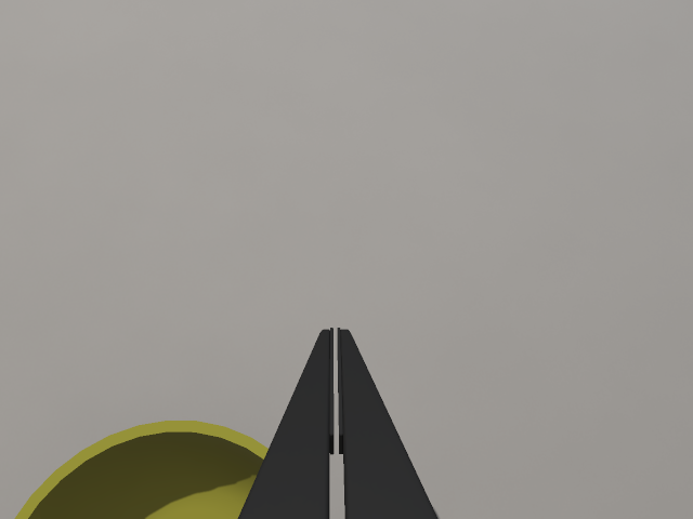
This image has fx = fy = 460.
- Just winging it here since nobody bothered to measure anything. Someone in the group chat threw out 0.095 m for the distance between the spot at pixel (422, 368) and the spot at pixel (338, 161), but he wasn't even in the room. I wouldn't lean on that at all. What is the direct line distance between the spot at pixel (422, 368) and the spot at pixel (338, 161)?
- 0.083 m
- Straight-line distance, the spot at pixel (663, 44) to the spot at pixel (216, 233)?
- 0.204 m
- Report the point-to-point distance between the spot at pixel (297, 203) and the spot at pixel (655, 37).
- 0.172 m
